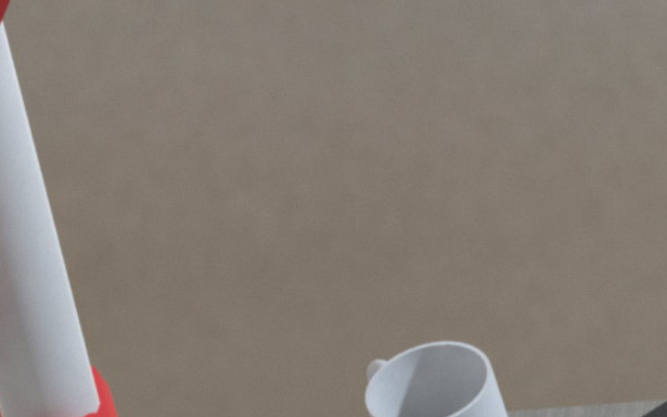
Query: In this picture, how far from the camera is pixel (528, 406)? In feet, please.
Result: 9.5 ft
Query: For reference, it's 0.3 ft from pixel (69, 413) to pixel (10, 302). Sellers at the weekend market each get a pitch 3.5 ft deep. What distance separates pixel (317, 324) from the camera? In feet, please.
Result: 8.7 ft
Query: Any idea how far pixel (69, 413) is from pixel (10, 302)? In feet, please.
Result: 0.3 ft
